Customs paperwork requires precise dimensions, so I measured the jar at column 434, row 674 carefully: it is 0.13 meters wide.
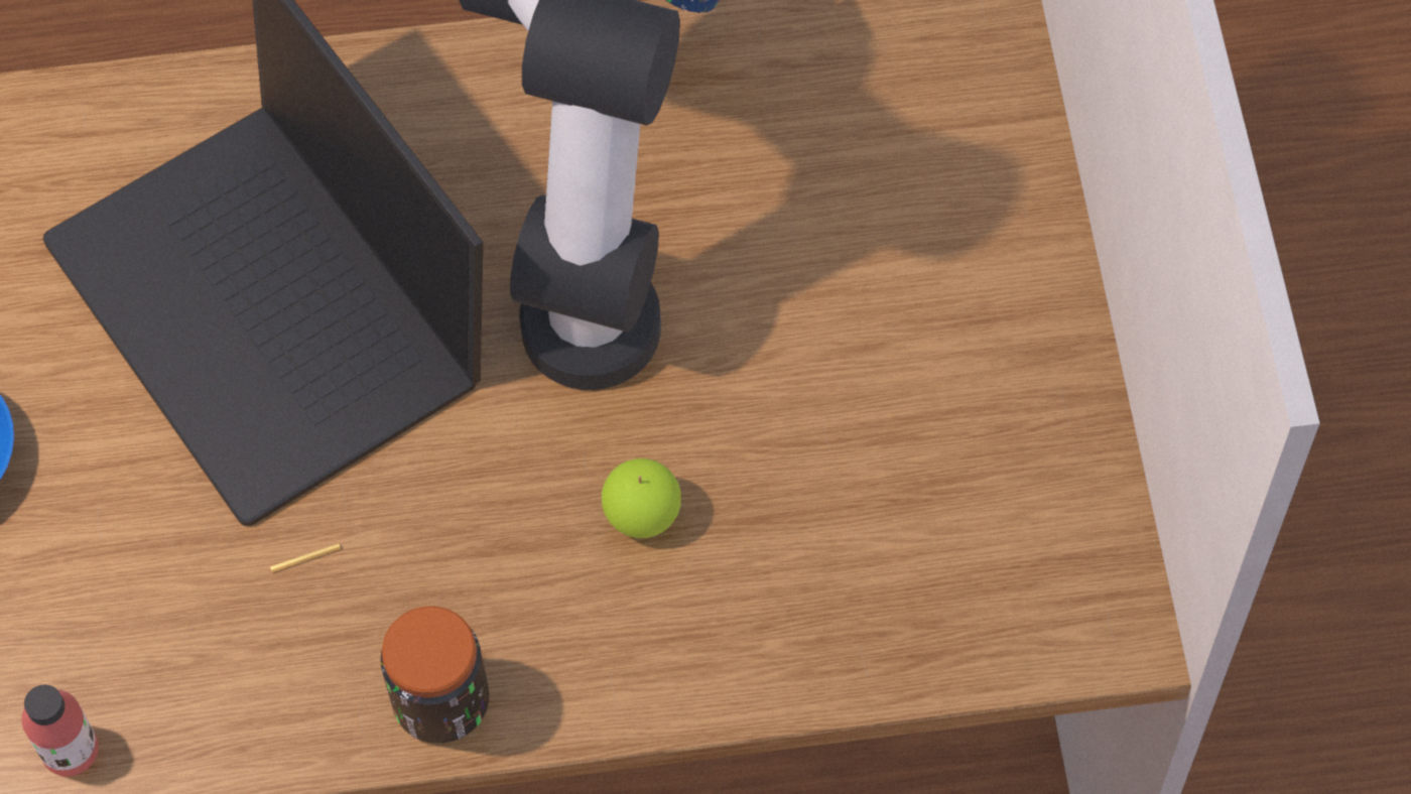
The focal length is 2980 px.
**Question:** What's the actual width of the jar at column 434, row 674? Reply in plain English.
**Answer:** The span of the jar at column 434, row 674 from edge to edge is 0.13 meters.

